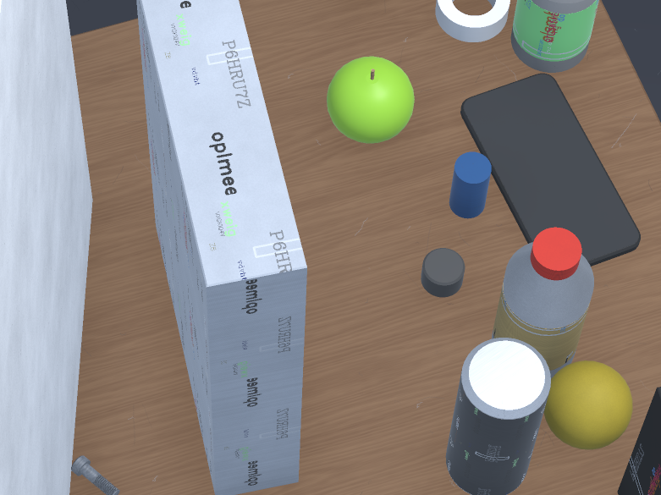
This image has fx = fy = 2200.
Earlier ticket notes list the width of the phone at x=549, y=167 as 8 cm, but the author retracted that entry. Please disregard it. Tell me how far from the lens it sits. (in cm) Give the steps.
Real size ≈ 7.4 cm
Edge pixels: (504, 199), (594, 150)
Size in pixels = √((594 − 504)² + (199 − 150)²) = 102 px
Depth = focal length × real size ÷ size in pixels = 2200 × 7.4 ÷ 102 = 159.6 cm
